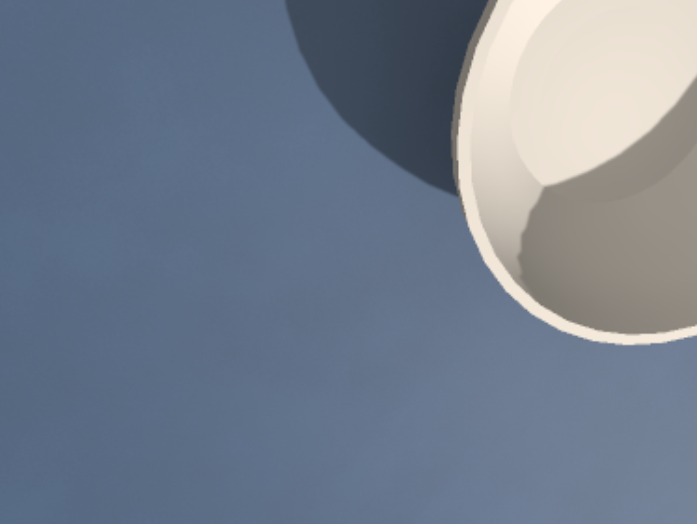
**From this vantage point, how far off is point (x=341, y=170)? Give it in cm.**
19.9

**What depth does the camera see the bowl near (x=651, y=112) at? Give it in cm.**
20.7

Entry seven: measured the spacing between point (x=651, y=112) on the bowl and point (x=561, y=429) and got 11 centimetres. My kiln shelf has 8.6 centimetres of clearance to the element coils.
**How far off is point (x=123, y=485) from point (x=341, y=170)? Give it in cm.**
11.6

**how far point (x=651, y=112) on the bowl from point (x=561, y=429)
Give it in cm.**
11

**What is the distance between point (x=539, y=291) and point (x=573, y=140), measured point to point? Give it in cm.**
4.6

